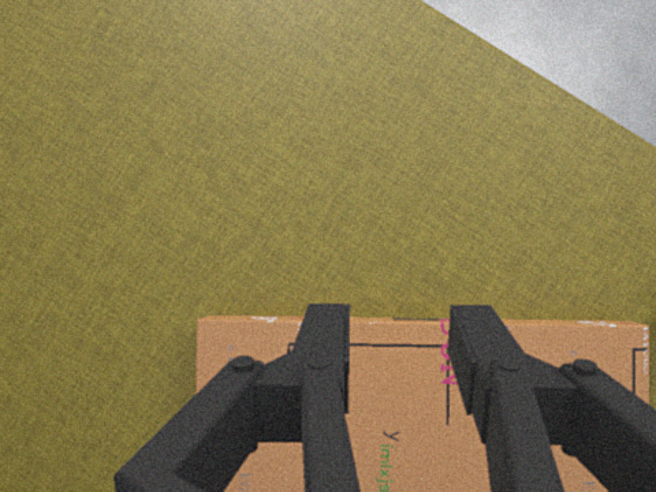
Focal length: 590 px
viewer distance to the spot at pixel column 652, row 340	31.9cm
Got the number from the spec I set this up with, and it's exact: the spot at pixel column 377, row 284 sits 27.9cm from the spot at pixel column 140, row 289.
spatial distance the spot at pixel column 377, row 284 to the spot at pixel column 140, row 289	27.9cm
